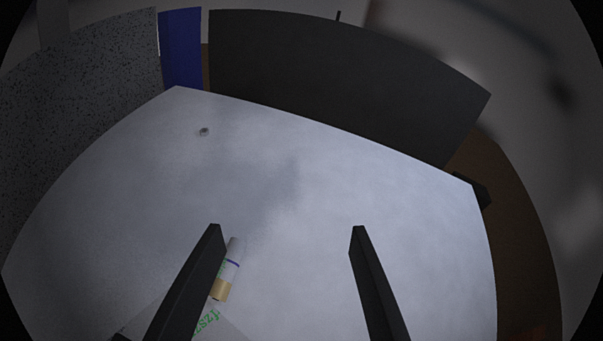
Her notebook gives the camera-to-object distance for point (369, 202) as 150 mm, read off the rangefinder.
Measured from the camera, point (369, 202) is 150 mm away.
